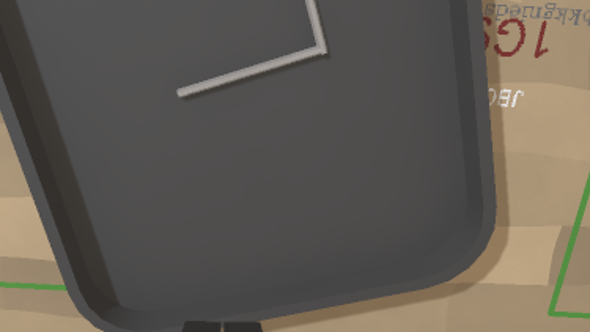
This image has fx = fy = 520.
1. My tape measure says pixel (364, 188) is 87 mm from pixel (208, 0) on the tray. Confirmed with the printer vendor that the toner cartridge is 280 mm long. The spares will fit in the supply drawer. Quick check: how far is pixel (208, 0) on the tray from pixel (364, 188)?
According to the information above, 87 mm.
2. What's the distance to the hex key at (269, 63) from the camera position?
That's 173 mm.
